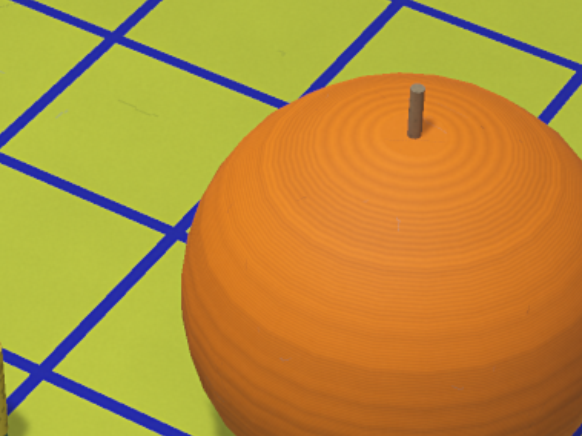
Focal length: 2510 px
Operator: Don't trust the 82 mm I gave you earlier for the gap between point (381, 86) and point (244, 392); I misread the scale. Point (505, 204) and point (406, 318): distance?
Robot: 27 mm
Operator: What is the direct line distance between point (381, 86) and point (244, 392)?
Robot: 59 mm
